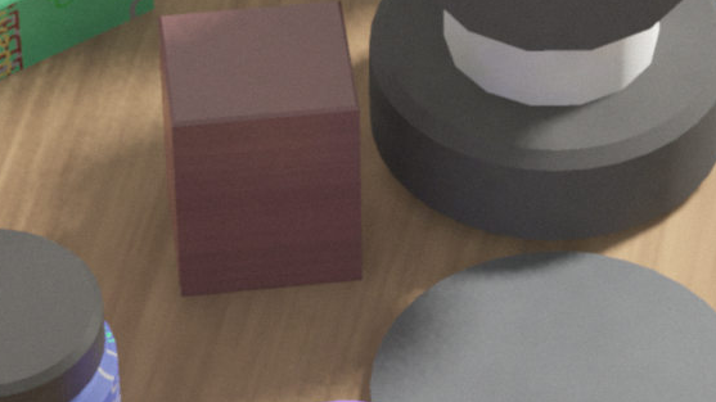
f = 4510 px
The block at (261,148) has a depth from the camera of 1.2 meters.
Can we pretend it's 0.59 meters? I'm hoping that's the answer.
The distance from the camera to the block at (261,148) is 1.2 meters.
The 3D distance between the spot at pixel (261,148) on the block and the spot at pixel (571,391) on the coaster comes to 0.11 meters.
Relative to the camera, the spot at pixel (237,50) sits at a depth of 1.21 meters.
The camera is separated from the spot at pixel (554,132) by 1.23 meters.
